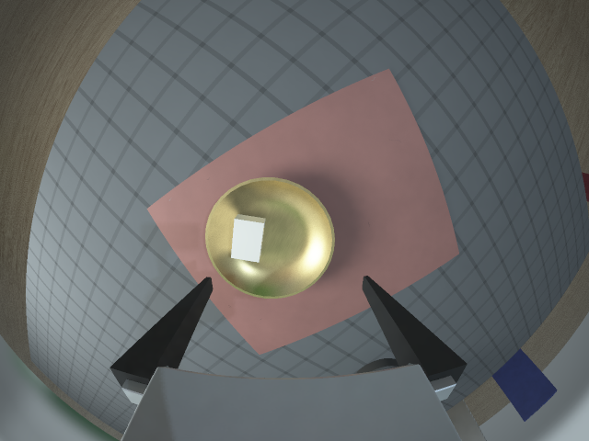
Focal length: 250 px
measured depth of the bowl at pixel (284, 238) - 27 cm
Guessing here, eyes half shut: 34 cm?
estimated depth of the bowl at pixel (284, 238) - 27 cm
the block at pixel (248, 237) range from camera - 25 cm
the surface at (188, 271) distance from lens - 29 cm
